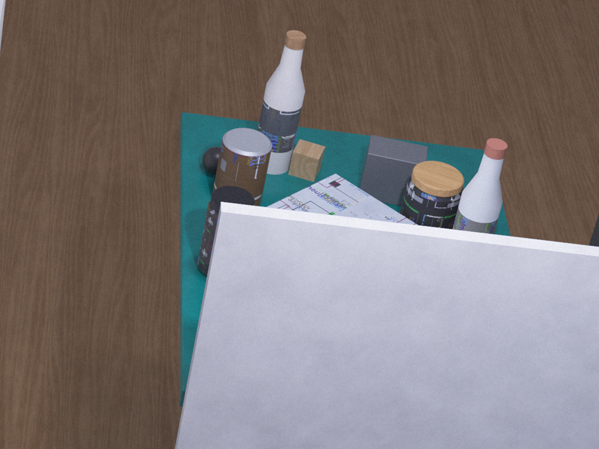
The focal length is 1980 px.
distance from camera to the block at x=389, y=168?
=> 301 cm
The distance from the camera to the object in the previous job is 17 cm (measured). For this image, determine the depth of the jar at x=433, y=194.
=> 287 cm
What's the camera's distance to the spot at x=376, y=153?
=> 300 cm
